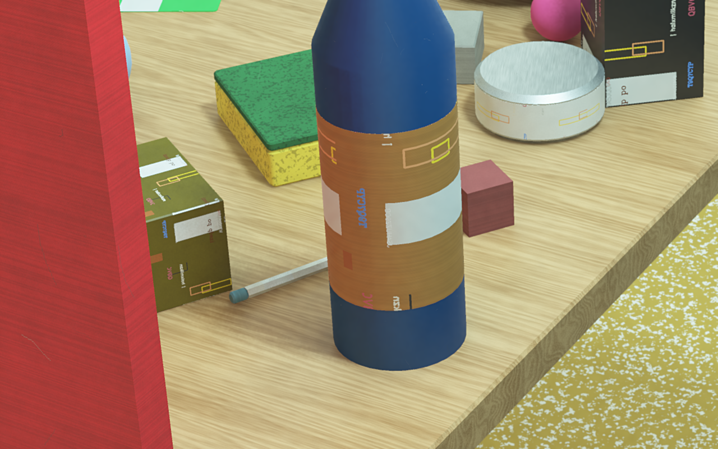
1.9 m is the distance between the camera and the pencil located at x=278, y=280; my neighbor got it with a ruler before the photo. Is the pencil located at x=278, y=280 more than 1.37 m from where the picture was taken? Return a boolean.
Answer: true
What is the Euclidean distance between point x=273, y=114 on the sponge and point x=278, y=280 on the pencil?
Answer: about 0.22 m
